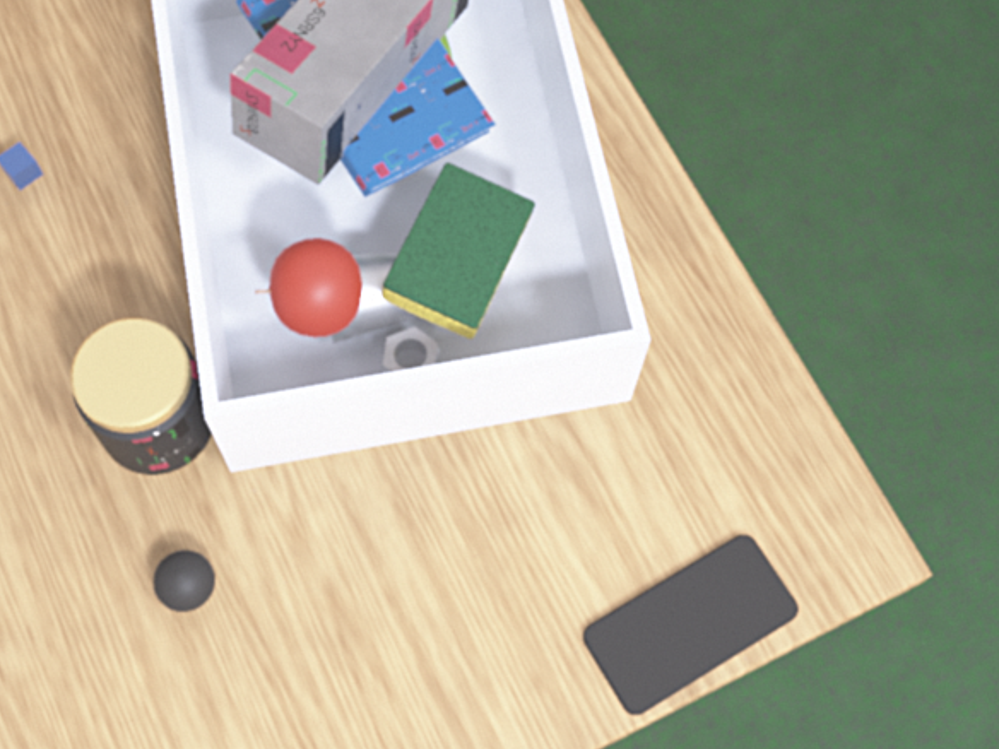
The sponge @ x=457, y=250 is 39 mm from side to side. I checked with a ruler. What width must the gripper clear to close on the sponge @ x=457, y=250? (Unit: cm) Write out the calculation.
Physical size = 3.9 cm (your figure)
No estimate is needed, so the answer is 3.9 cm.
